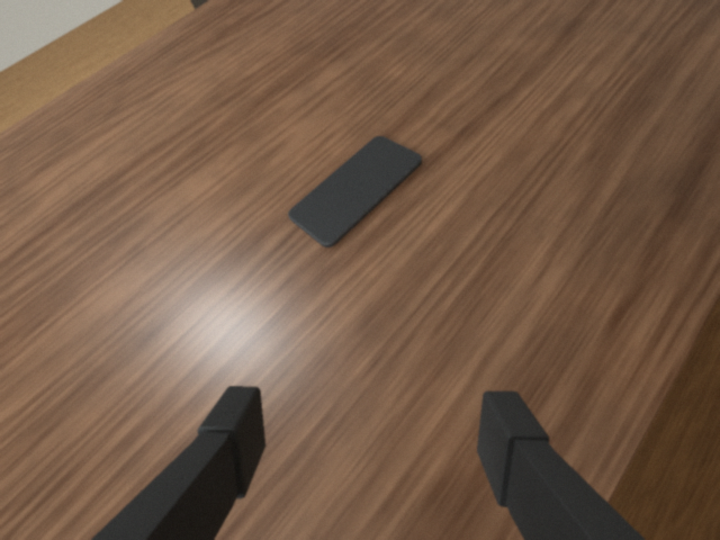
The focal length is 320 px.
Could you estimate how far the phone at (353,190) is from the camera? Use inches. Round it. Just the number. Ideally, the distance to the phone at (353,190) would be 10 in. 14
